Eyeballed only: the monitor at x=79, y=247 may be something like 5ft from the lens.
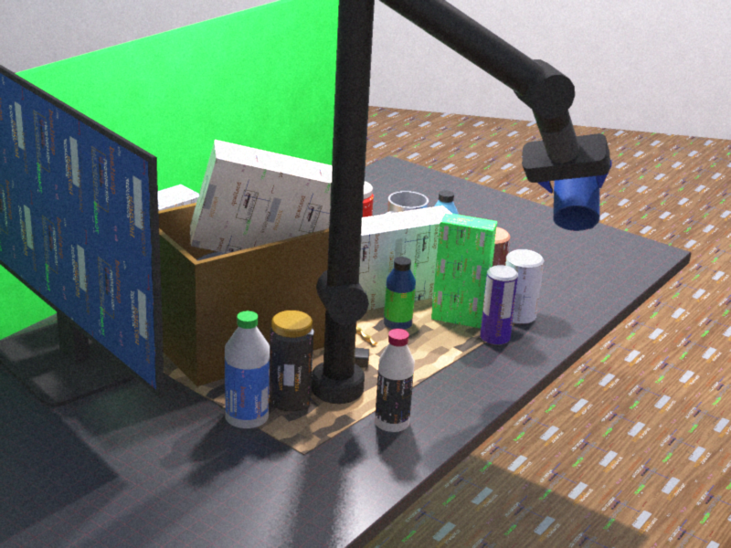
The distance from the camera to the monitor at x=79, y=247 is 6ft.
